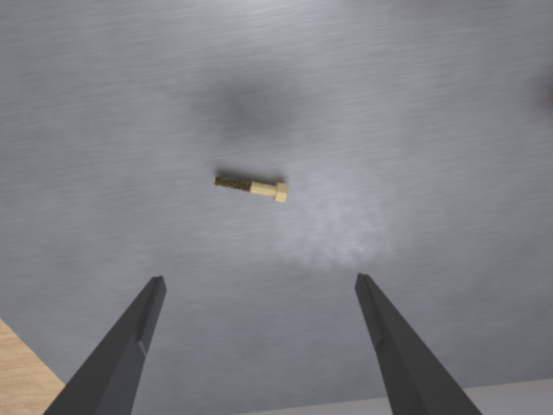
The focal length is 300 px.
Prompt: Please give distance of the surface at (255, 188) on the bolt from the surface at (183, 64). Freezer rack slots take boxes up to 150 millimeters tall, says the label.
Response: 85 millimeters

